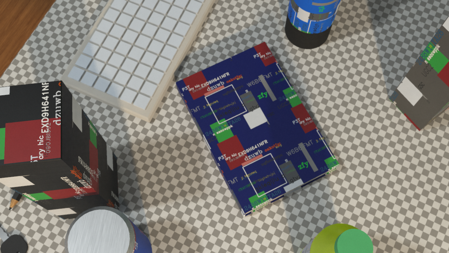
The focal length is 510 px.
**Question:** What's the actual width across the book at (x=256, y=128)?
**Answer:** 0.129m

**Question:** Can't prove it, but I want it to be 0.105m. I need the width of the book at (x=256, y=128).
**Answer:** 0.129m

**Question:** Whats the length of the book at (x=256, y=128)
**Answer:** 0.188m

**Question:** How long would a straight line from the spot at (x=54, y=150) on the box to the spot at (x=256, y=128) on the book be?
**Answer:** 0.278m

